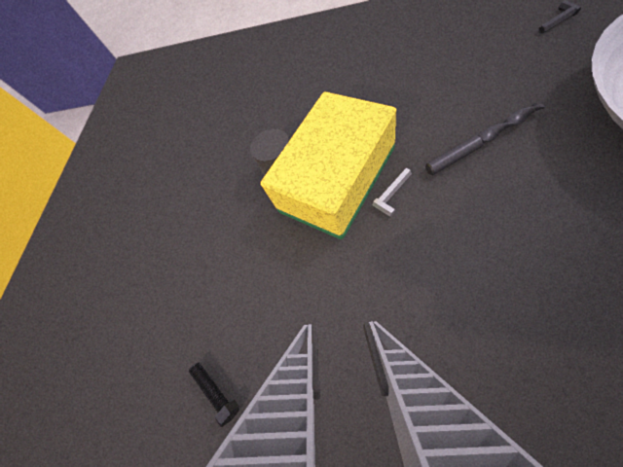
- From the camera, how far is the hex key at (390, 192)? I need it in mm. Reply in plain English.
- Looks like 203 mm.
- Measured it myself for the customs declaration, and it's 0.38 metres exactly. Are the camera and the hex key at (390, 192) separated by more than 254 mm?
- yes
